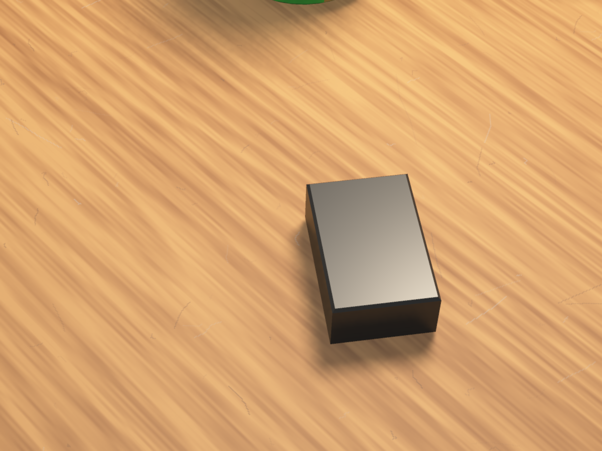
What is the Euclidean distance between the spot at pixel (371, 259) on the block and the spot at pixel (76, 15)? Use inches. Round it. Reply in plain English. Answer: They're about 8 inches apart.
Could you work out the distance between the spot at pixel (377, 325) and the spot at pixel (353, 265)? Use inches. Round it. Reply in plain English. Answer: My estimate is 1 inch.
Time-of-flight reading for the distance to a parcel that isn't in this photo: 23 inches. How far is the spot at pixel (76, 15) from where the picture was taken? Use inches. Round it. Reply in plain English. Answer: Depth: 23 inches.
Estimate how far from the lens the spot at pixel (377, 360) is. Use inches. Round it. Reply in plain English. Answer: I'd estimate 18 inches.
